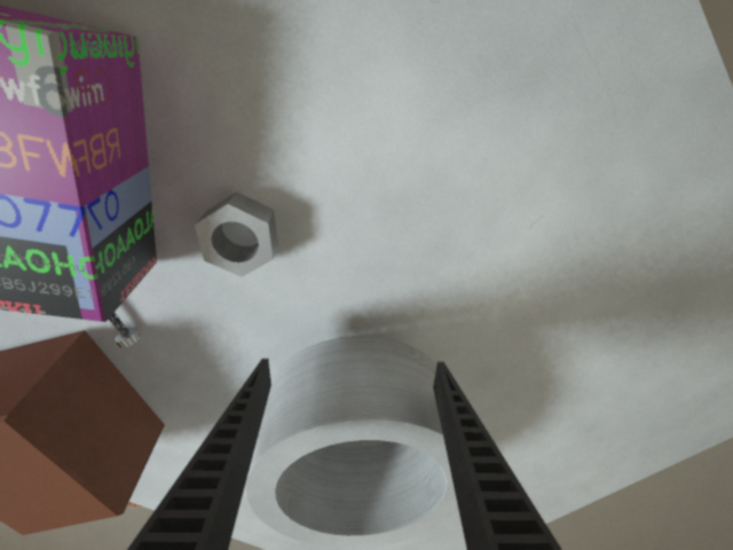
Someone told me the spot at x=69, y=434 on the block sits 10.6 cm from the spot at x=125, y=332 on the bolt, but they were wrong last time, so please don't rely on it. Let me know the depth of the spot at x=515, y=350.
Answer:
19.2 cm
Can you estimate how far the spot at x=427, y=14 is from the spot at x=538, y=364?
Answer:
16.9 cm
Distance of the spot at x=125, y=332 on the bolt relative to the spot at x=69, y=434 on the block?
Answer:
4.3 cm
